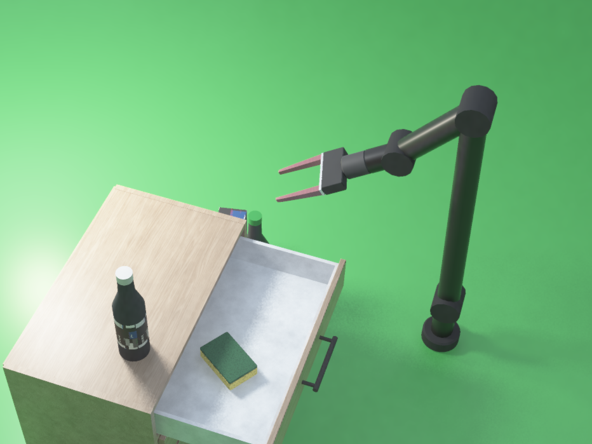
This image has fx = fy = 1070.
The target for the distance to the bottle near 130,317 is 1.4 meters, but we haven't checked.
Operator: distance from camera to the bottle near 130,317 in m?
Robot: The bottle near 130,317 is at a depth of 1.92 meters.
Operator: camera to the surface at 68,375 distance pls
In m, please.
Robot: The distance from the camera to the surface at 68,375 is 2 meters.
